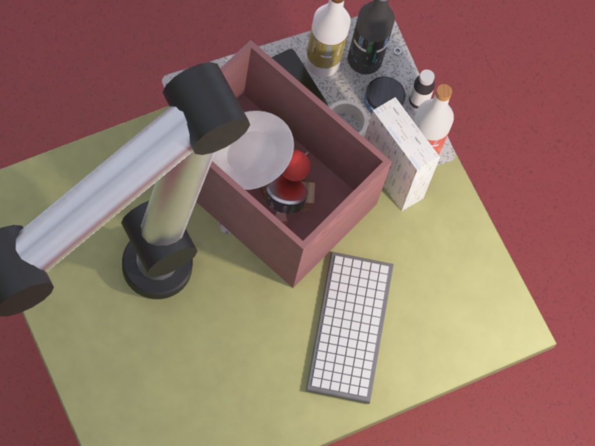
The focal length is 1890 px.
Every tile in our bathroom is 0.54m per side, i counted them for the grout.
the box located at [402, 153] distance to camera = 3.74m
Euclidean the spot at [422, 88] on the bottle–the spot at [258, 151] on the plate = 0.38m
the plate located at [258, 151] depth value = 3.83m
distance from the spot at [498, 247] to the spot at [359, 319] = 0.34m
